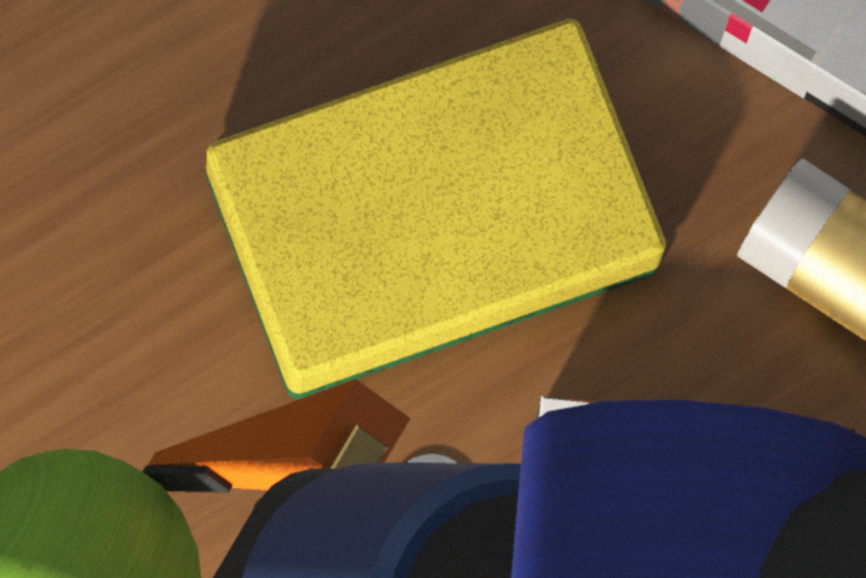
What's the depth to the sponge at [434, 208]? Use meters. Around 1.71 m.
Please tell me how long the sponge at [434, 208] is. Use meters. Around 0.11 m.
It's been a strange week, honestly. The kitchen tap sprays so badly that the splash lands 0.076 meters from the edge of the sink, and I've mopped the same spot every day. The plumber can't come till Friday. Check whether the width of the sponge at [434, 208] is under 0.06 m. No.
